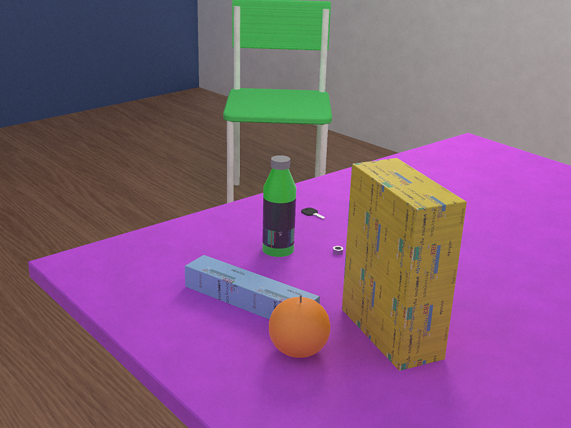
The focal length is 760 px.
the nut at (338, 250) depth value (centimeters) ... 123
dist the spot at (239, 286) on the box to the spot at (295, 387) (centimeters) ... 20
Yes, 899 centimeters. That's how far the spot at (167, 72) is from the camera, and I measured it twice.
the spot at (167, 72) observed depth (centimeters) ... 899
